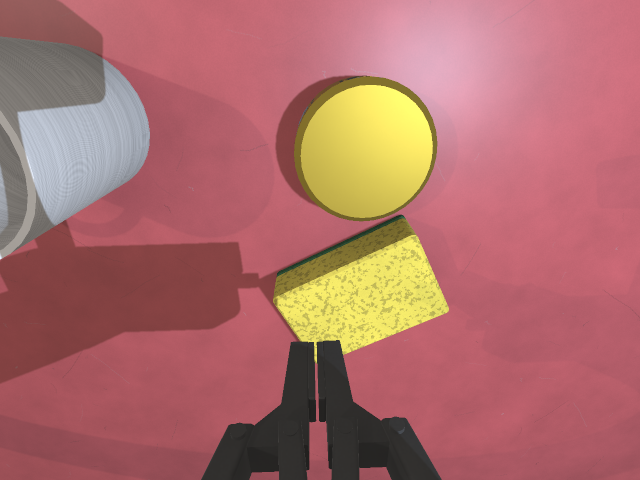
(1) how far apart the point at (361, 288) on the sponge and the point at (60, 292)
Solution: 0.238 m
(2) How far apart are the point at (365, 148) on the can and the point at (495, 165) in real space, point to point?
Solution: 0.105 m
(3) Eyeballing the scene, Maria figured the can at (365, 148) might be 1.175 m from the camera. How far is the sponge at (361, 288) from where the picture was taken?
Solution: 0.243 m
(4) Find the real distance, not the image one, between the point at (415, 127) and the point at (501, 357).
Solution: 0.239 m
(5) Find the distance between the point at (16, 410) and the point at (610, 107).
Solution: 0.548 m
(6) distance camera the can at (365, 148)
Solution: 0.206 m
